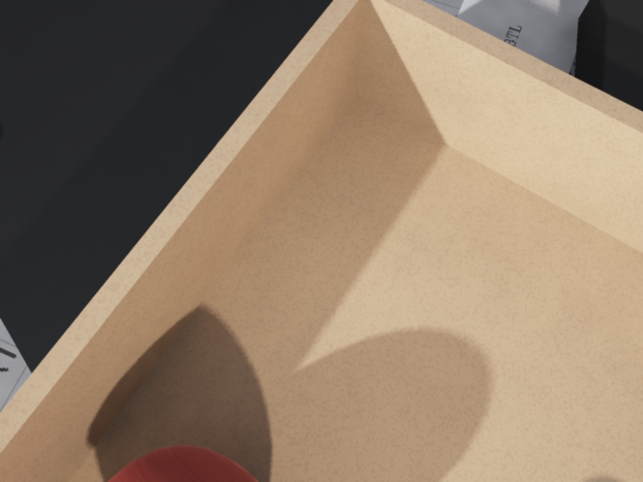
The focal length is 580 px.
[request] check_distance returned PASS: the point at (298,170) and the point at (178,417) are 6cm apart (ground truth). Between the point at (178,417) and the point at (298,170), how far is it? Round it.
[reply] 6cm.
